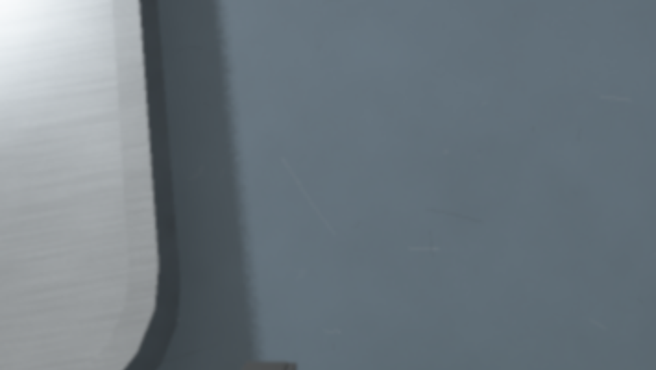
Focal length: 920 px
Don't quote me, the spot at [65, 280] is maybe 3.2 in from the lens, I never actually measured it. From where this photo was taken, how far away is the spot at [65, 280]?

10.7 in

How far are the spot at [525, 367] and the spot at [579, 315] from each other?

0.8 in

